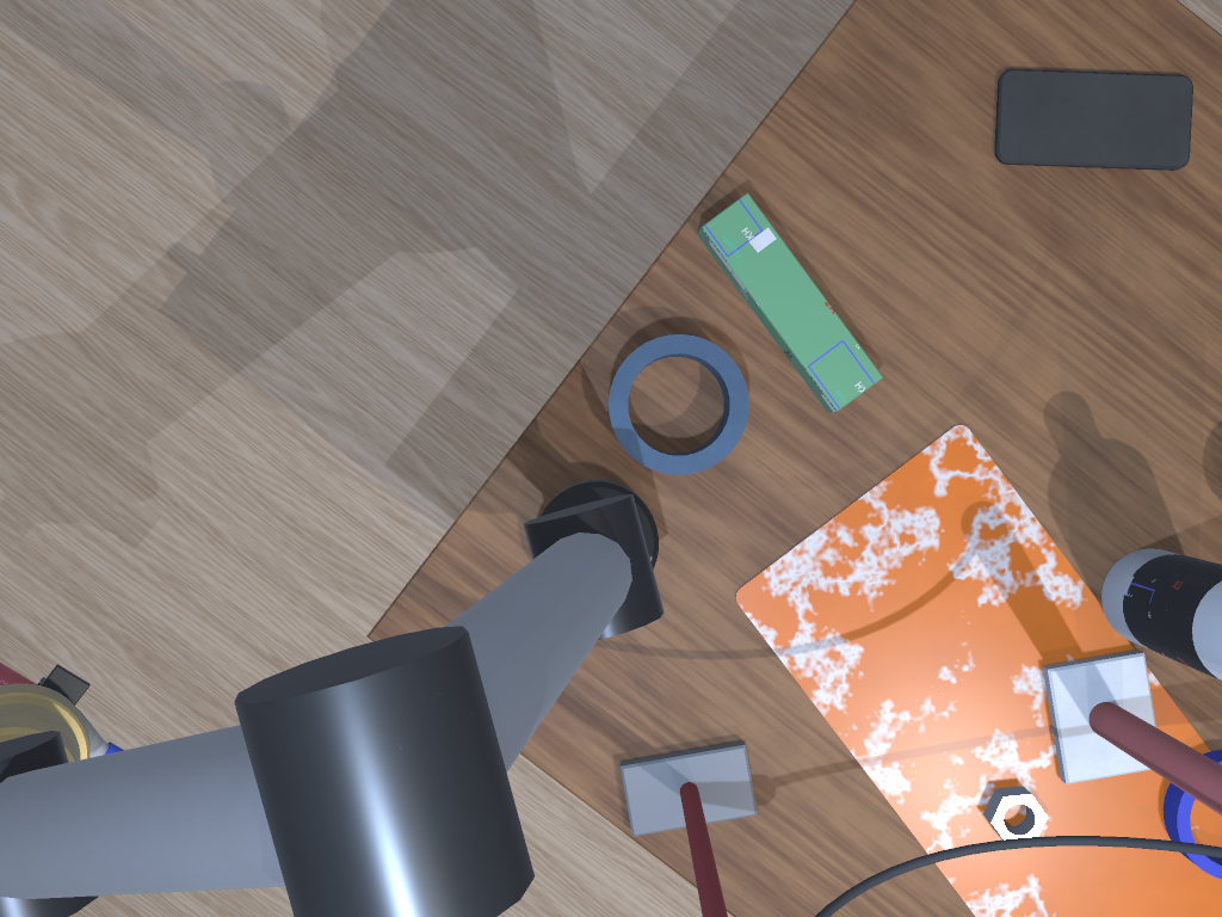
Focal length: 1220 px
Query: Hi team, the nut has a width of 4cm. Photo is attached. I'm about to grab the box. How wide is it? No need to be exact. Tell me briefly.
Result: Measured across, the box comes to 4cm.
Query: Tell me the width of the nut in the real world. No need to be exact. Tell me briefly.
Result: The width of the nut is 4cm.
